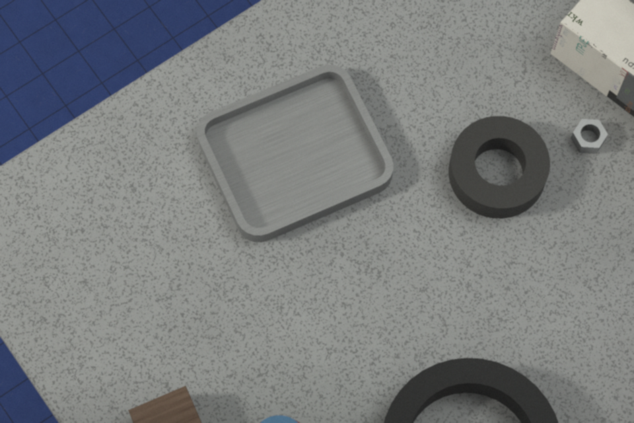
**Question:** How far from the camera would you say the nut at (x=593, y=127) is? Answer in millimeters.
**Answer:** Maybe 1114 millimetres.

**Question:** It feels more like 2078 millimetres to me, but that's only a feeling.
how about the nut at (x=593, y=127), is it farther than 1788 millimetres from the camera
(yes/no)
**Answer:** no

